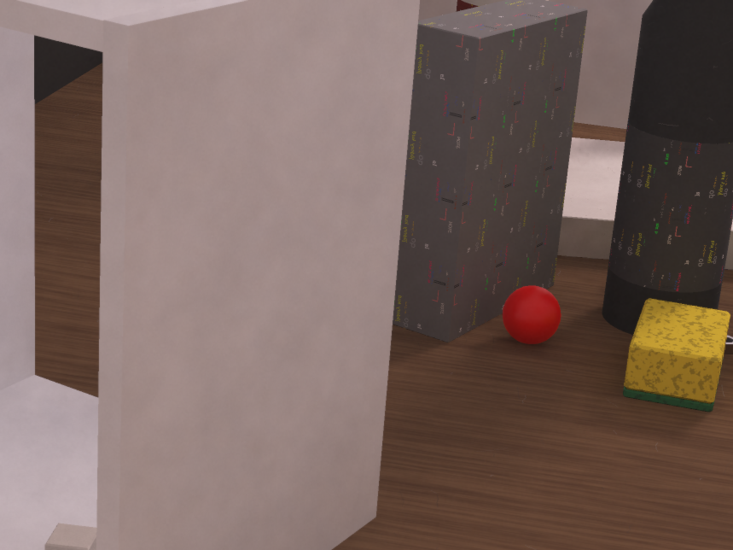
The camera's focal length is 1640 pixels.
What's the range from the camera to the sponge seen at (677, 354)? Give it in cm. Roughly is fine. Roughly 111 centimetres.
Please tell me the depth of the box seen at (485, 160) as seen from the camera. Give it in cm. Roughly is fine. Roughly 116 centimetres.
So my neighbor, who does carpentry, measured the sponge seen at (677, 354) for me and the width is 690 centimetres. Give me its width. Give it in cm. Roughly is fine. That 690 centimetres doesn't fit this picture. I'd estimate 6 centimetres.
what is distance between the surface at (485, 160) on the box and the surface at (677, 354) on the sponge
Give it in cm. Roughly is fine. 19 centimetres
